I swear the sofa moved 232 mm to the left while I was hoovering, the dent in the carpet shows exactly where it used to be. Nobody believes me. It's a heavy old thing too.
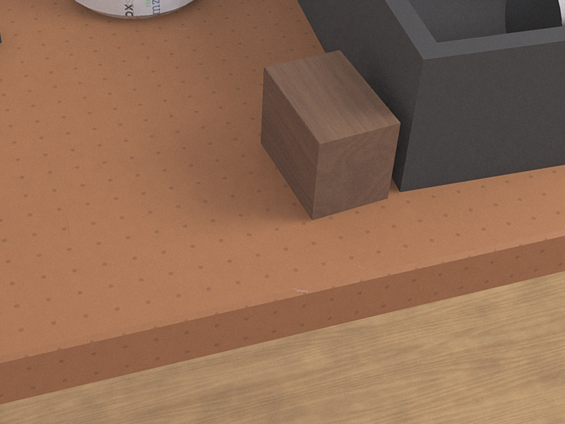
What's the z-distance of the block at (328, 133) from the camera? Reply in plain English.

Depth: 415 mm.

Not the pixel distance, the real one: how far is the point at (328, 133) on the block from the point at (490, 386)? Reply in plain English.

~1192 mm

